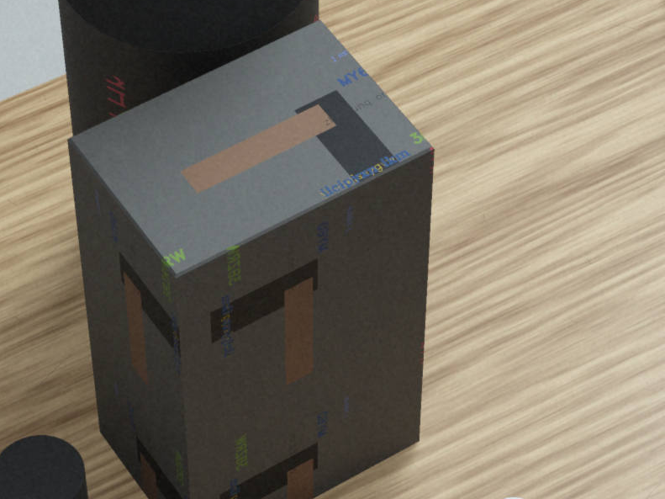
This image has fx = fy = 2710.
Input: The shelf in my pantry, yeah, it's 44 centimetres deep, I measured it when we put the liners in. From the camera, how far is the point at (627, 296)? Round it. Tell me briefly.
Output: Seen from the camera, the point at (627, 296) lies at a depth of 101 centimetres.
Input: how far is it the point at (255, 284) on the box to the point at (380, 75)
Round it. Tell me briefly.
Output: Straight-line distance, the point at (255, 284) on the box to the point at (380, 75): 26 centimetres.
